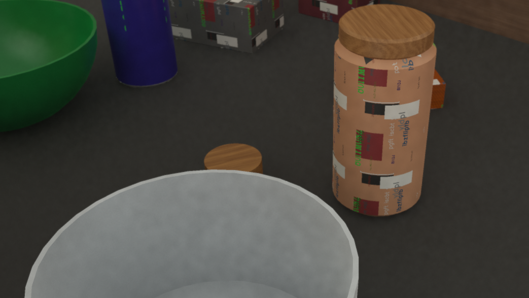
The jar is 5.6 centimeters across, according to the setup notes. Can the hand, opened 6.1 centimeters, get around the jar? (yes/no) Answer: yes
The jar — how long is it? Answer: about 12.8 centimeters
